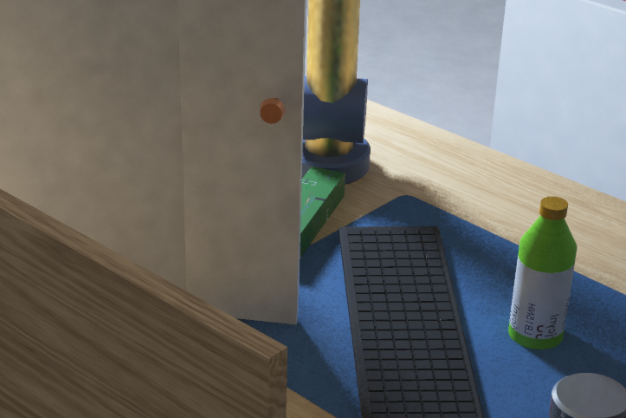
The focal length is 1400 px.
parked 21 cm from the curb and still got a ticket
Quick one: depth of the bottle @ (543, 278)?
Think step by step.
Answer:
True size ≈ 6.2 cm
Opposite edges: (516, 268), (571, 276)
Size in the image = √((571 - 516)² + (276 - 268)²) = 56 px
Distance = focal length × true size / size in the image = 1400 × 6.2 / 56 = 155.0 cm
